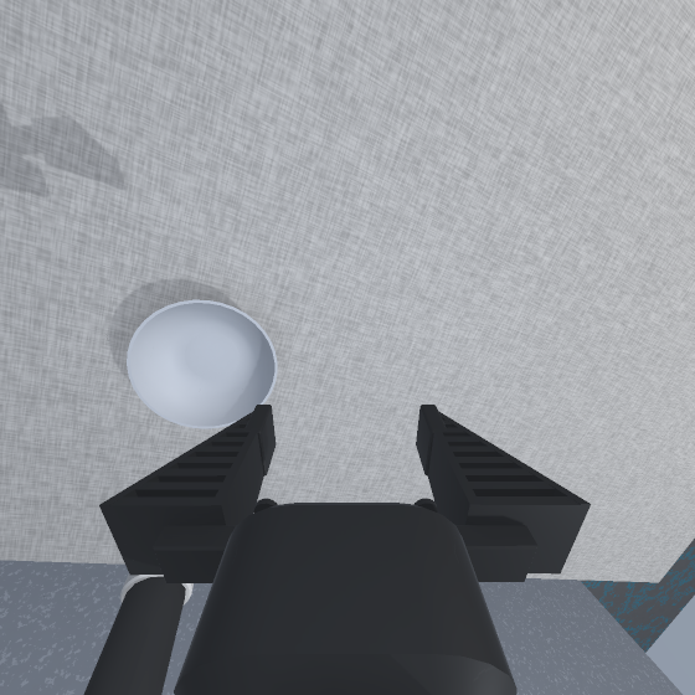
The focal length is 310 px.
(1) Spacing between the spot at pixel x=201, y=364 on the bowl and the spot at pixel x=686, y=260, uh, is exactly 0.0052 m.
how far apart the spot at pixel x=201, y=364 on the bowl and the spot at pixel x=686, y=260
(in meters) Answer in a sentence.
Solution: I think there's been a mix-up: it looks like 0.721 m, not 0.0052 m.
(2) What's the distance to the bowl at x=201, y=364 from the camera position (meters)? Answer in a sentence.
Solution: It's roughly 0.355 m from the lens.
